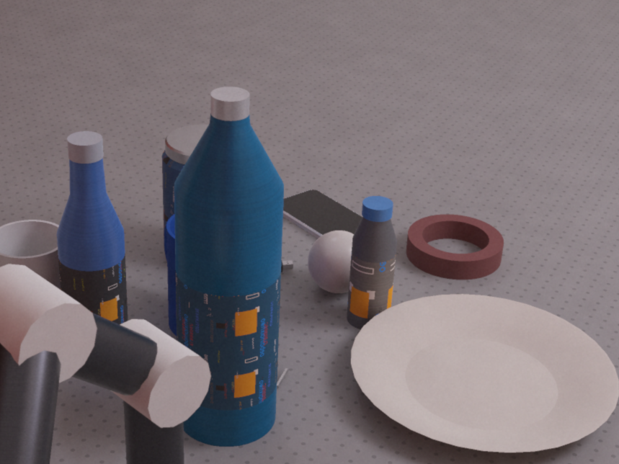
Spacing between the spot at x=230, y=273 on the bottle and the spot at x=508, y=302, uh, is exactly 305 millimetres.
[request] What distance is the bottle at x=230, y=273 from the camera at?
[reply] 711 millimetres
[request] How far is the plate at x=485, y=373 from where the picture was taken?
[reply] 862 millimetres
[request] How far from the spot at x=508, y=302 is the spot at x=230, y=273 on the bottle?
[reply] 305 millimetres
